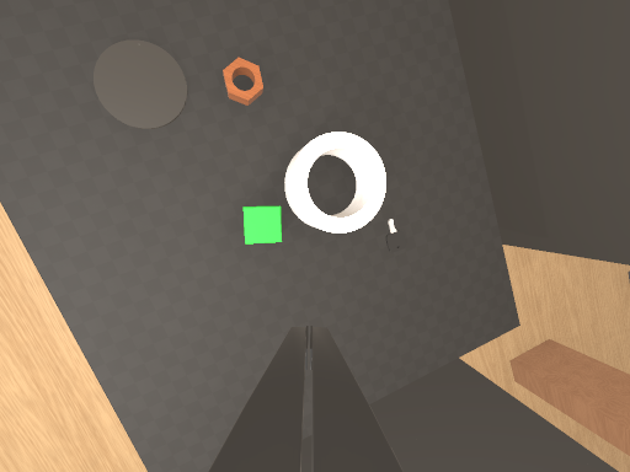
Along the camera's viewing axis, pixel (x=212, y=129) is 34.2 cm out.
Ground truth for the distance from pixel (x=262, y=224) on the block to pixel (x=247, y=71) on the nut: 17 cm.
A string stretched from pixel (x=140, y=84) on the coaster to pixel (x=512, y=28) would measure 69.2 cm.
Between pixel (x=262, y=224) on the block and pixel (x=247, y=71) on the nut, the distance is 17 cm.
